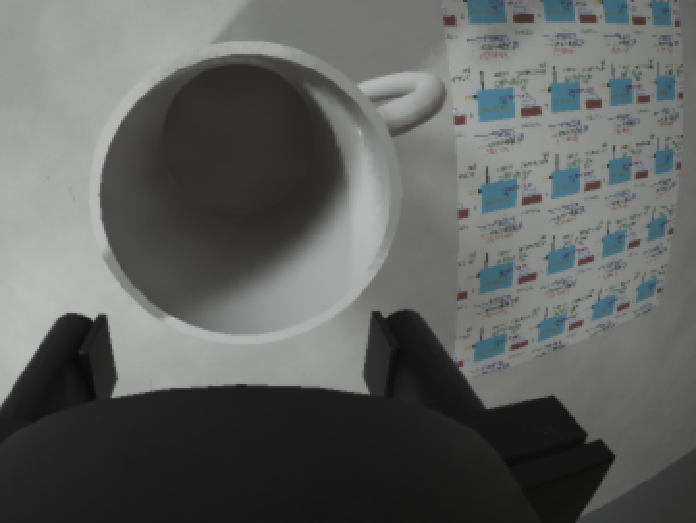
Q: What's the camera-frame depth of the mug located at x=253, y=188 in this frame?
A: 22 cm
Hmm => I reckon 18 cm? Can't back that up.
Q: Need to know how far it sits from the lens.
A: 22 cm
